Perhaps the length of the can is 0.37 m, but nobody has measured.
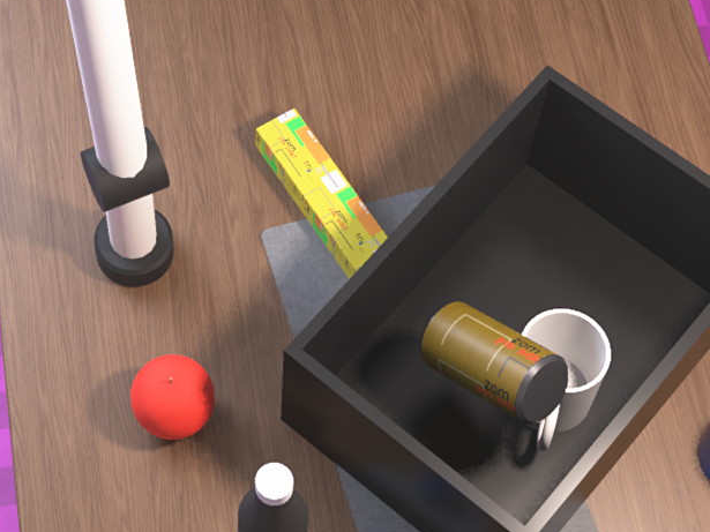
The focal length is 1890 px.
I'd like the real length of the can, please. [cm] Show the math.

Distance from the camera ~ 166.2 cm
Endpoints: (426, 325), (561, 400)
Size in the image = sqrt((561 - 426)**2 + (400 - 325)**2) = 154 px
Physical size = distance from the camera * size in the image / focal length = 166.2 * 154 / 1890 = 13.5 cm
